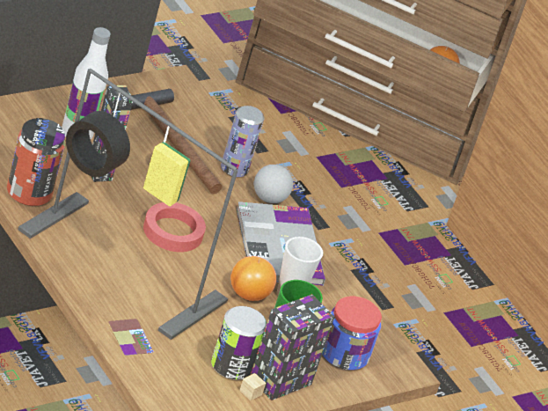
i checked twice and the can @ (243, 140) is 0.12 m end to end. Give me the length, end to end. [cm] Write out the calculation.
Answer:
Physical size ≈ 12.0 cm (from the question)
So the length is 12.0 cm.
